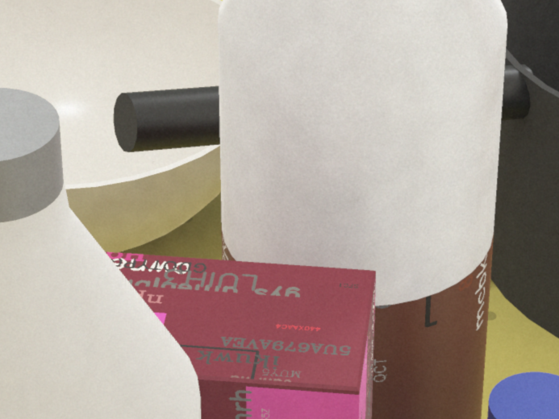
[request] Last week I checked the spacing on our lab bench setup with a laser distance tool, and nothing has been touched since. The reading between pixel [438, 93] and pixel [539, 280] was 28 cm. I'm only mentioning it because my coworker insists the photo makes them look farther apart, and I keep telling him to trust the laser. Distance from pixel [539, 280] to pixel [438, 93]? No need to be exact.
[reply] 28 cm
